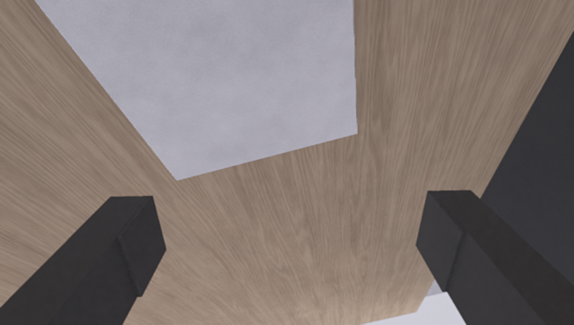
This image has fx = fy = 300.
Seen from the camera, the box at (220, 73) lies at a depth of 15 centimeters.
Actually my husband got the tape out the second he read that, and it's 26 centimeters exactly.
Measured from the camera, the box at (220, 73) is 26 centimeters away.
